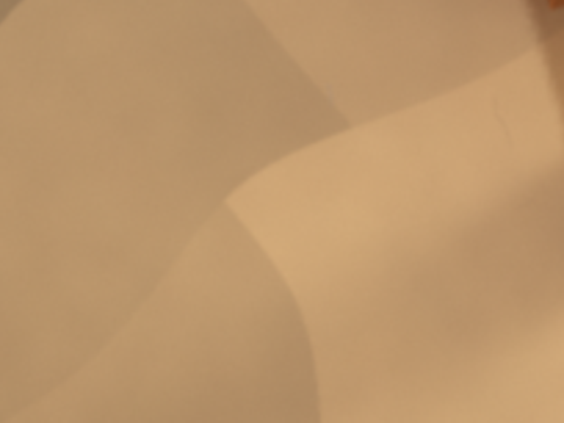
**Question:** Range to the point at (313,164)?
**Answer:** 8.3 inches

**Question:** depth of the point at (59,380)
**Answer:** 8.5 inches

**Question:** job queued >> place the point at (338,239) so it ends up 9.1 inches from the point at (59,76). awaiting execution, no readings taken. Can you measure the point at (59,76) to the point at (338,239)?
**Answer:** 2.4 inches

